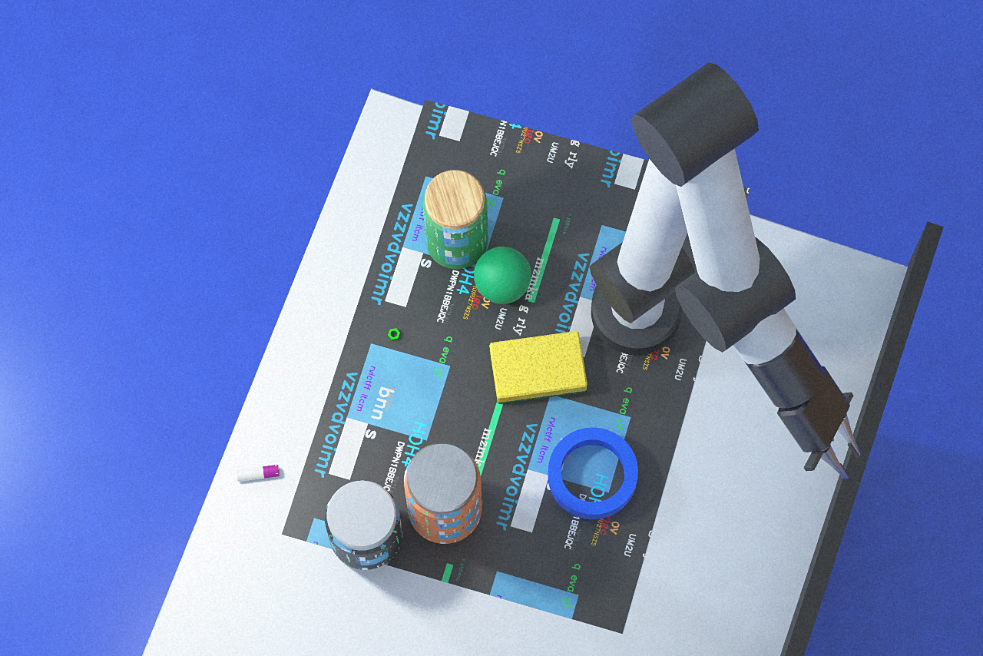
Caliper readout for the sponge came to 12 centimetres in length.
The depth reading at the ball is 343 centimetres.
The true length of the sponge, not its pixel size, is 12 centimetres.
